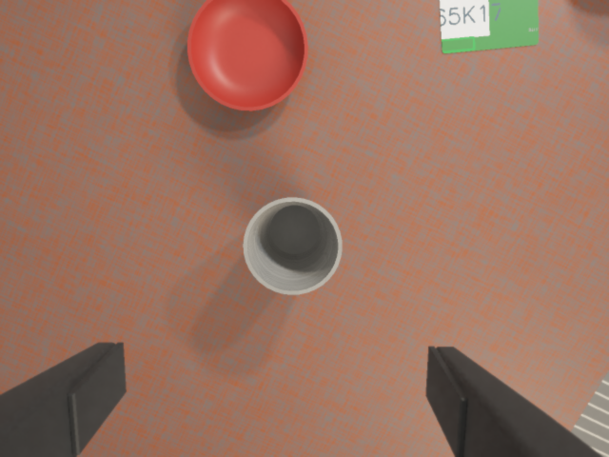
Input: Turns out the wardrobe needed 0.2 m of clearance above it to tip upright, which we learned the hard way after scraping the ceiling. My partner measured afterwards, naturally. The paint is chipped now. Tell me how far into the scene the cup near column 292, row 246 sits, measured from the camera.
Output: About 0.439 m
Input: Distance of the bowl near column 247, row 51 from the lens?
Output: About 0.413 m
